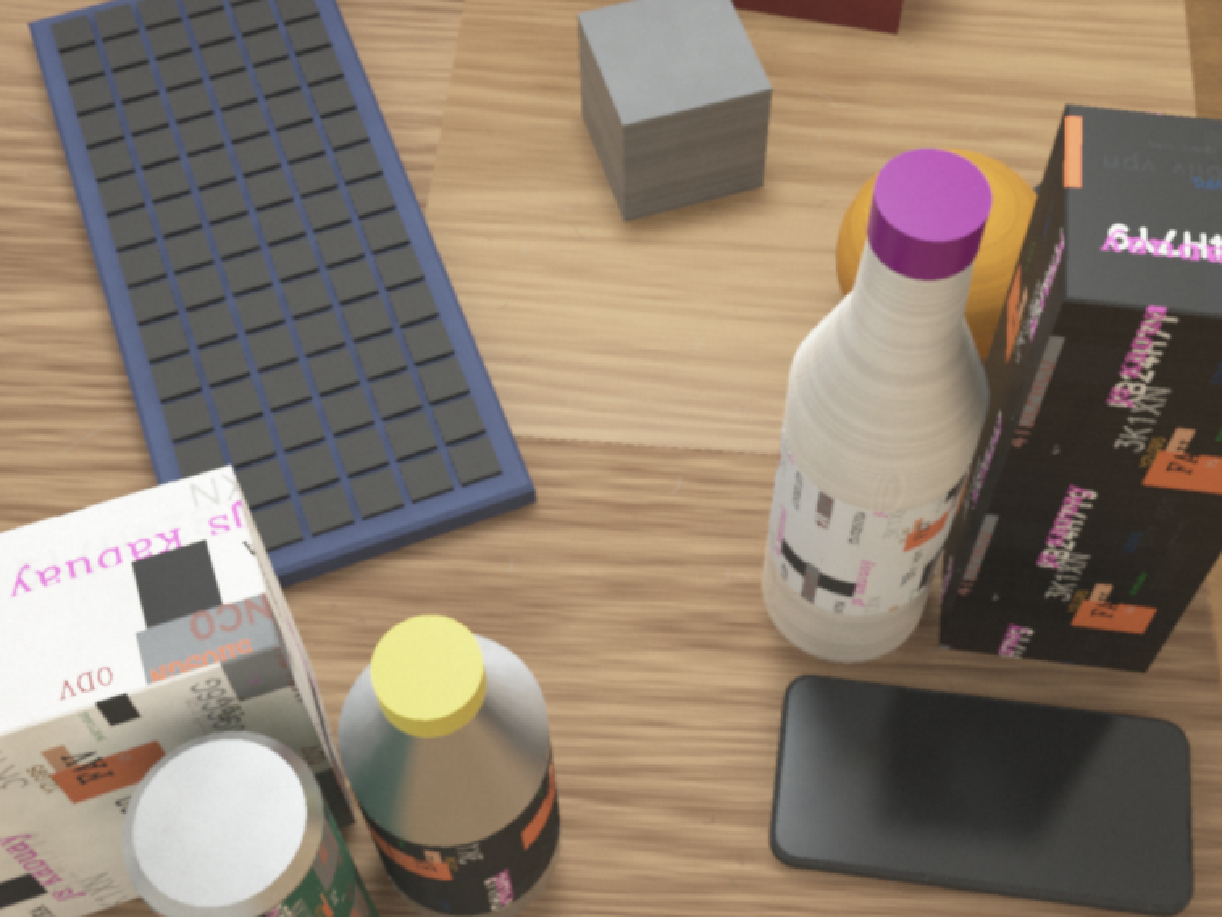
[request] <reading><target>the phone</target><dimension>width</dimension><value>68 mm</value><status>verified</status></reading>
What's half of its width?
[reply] 34 mm
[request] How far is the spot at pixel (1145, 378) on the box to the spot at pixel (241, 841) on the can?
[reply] 269 mm
